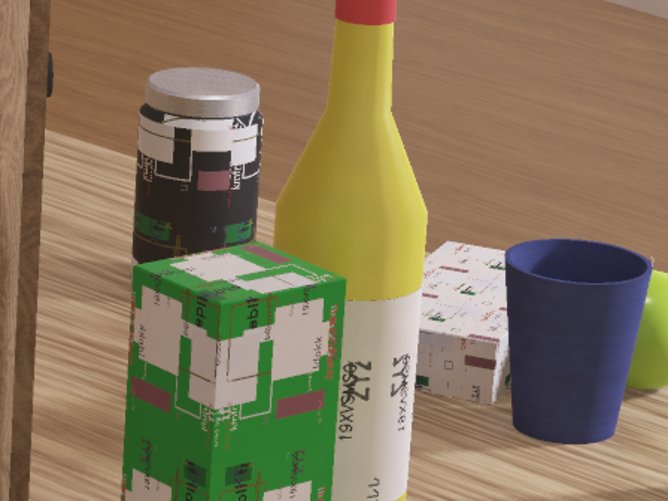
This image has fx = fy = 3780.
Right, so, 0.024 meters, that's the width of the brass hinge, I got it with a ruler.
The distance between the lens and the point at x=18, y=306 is 1.9 meters.
